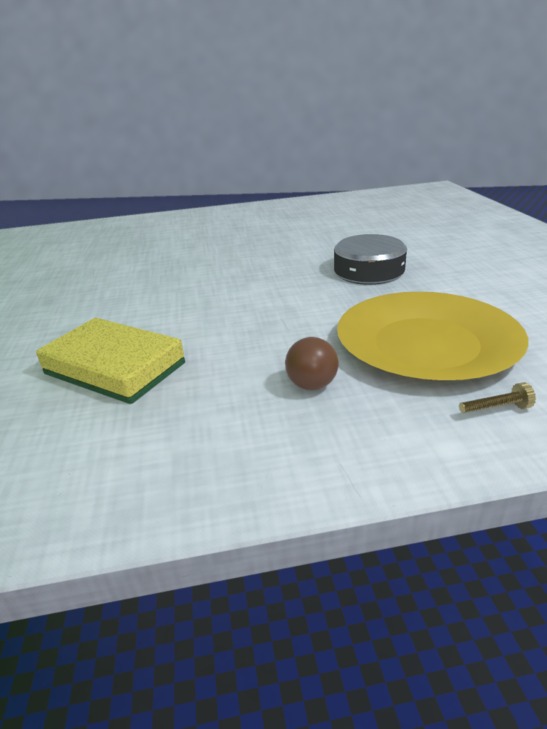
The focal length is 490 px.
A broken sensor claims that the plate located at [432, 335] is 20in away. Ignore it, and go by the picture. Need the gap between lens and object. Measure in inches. 17.7in.
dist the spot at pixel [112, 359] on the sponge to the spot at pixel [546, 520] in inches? 38.8in.
